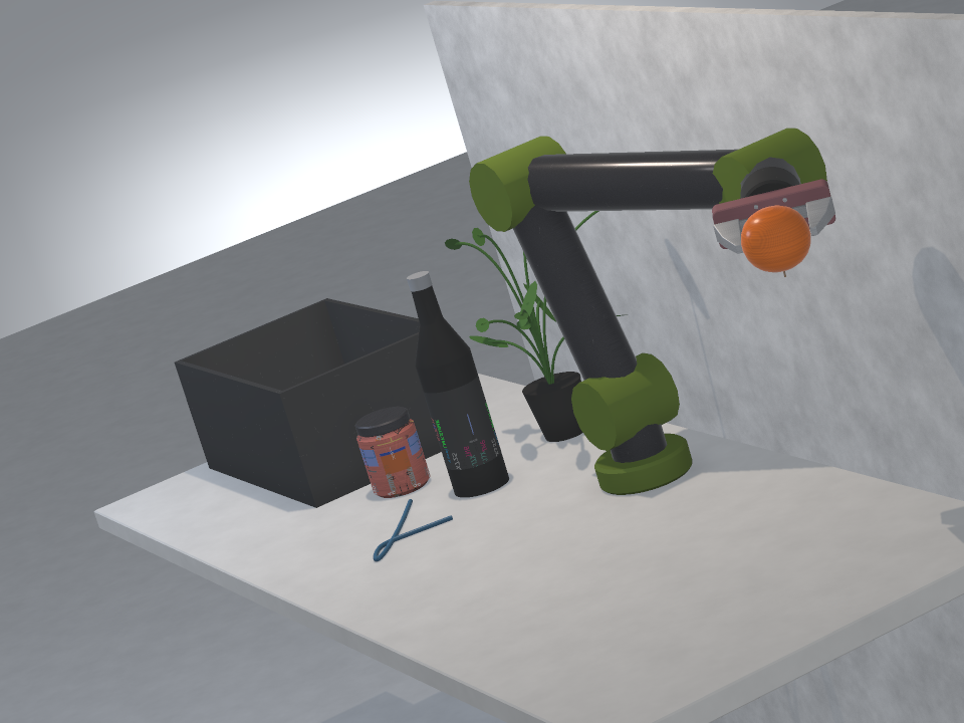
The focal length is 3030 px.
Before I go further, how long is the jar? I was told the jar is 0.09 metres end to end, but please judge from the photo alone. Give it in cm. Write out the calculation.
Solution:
Depth ≈ 408.7 cm
Edge pixels: (378, 410), (405, 494)
Span in pixels = √((405 − 378)² + (494 − 410)²) = 88 px
Physical span = depth × span in pixels ÷ focal length = 408.7 × 88 ÷ 3030 = 11.9 cm
